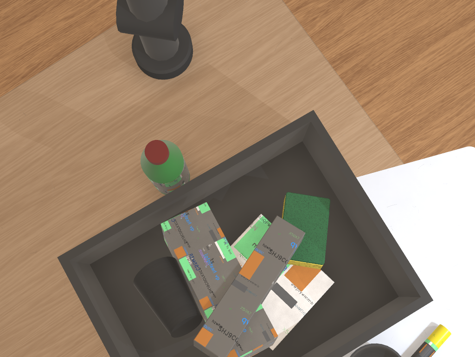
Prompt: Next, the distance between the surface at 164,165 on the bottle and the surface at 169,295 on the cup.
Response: 167 millimeters

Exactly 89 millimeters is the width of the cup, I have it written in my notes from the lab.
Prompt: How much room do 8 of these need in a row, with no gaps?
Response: 712 millimeters

